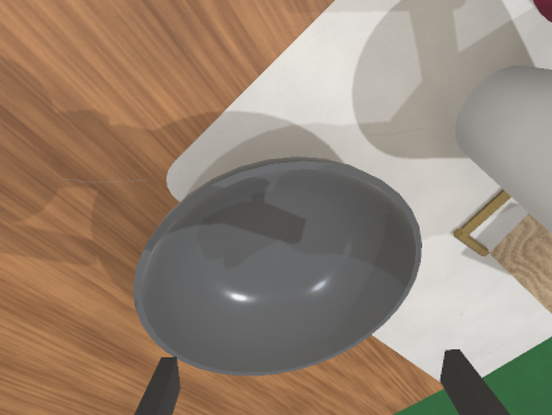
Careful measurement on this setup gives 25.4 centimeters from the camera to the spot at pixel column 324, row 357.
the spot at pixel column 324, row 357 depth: 25.4 centimeters
